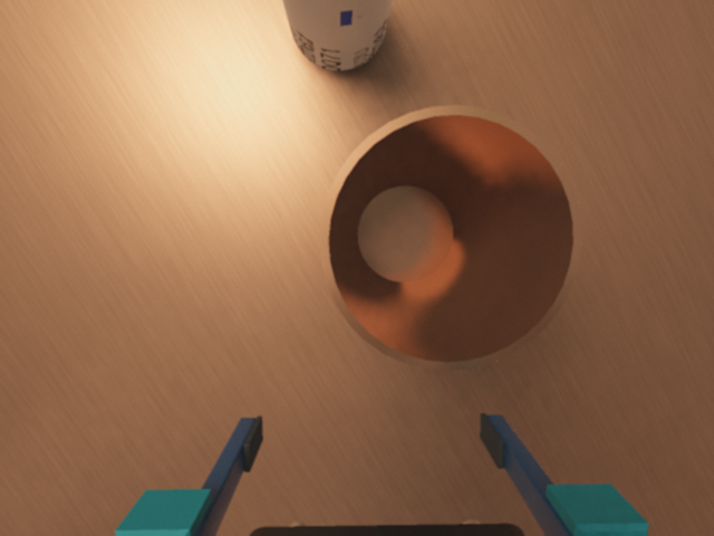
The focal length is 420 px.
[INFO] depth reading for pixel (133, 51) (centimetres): 23
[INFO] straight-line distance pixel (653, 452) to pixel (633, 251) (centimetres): 12.9
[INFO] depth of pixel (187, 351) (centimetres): 24.9
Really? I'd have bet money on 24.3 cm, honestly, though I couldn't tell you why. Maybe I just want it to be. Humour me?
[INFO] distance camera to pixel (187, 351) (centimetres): 24.9
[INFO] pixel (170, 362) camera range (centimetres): 24.9
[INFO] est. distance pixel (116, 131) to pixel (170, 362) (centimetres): 13.6
